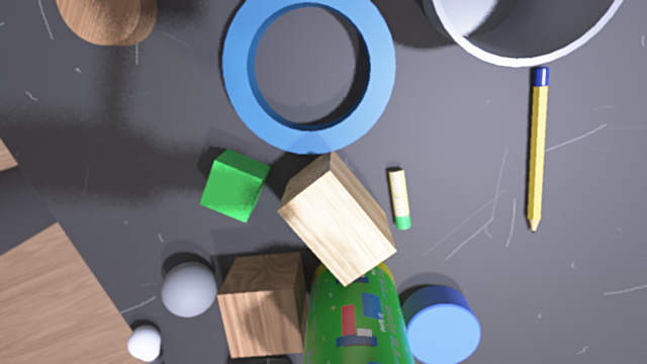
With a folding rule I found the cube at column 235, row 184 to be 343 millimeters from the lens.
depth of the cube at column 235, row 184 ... 343 millimeters
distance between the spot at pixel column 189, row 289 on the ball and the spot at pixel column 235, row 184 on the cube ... 117 millimeters
